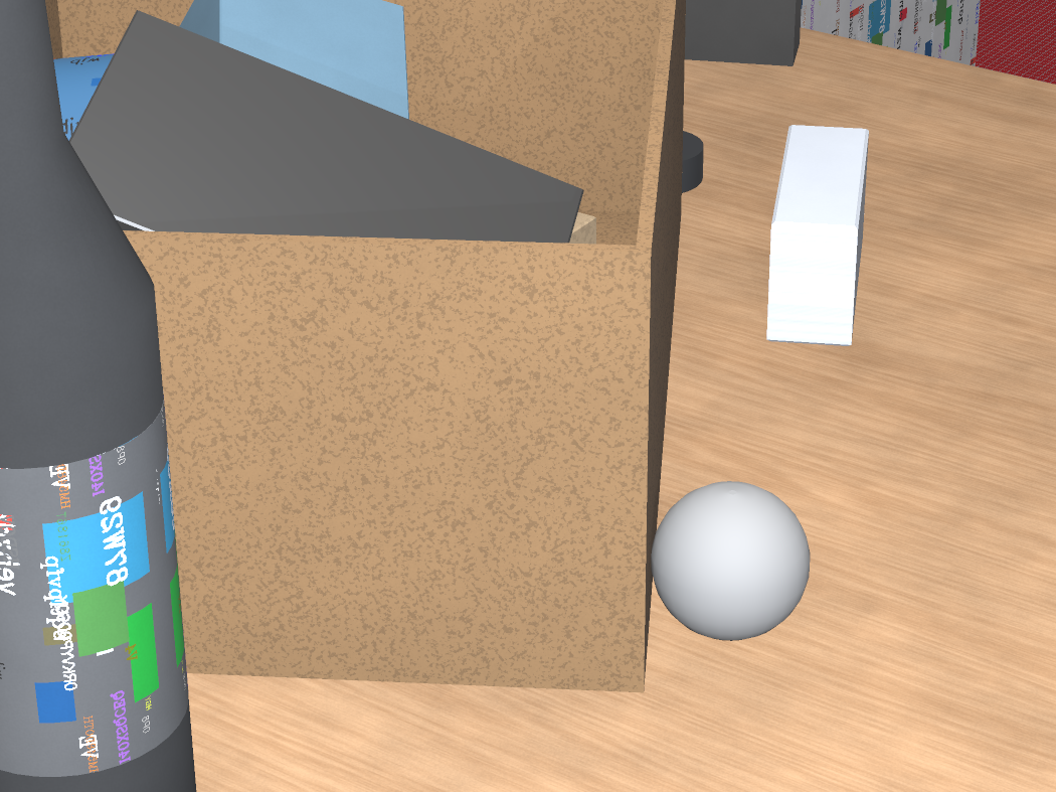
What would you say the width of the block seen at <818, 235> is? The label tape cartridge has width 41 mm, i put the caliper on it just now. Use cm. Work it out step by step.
Distance ~ 112.6 cm
Edge pixels: (772, 232), (862, 237)
Size in the image = sqrt((862 - 772)**2 + (237 - 232)**2) = 90 px
Focal length ~ 2640 px
True size = distance * size in the image / focal length = 112.6 * 90 / 2640 = 3.8 cm
